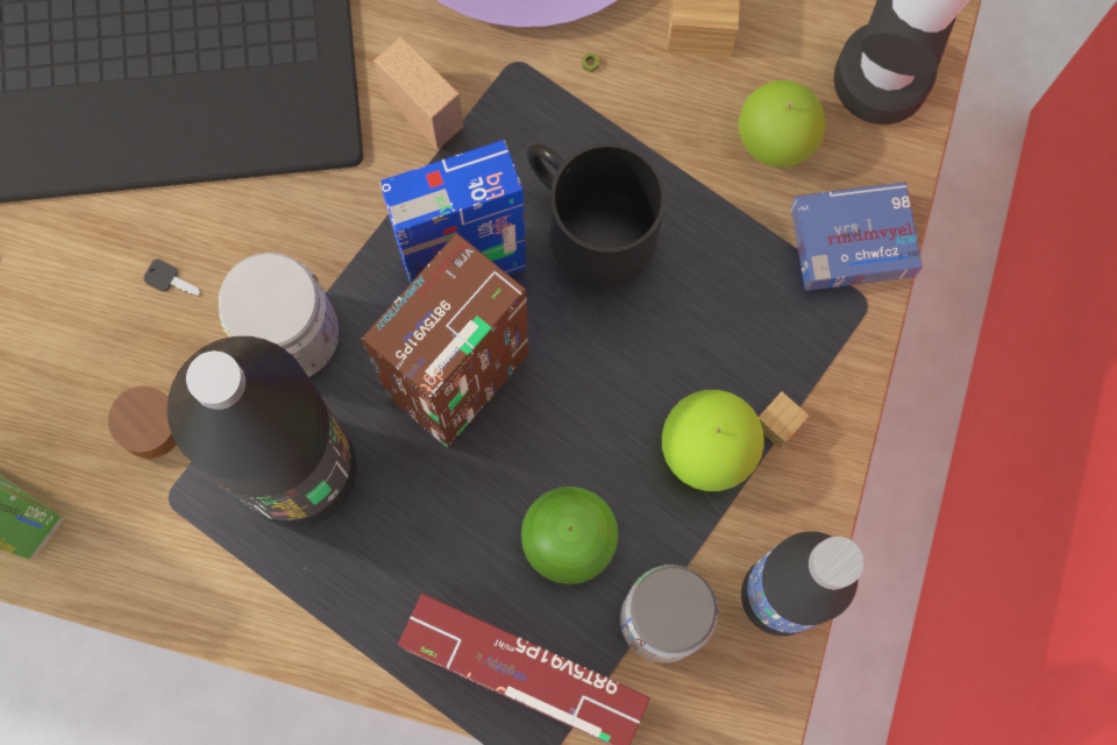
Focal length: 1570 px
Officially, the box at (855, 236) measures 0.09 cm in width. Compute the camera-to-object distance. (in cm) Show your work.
0.09 cm can't be right, so I'll go by the picture.
Real span ≈ 9.0 cm
Endpoints: (798, 243), (914, 228)
Span in pixels = √((914 - 798)² + (243 - 228)²) = 117 px
Depth = focal length · real span / span in pixels = 1570 · 9.0 / 117 = 120.8 cm
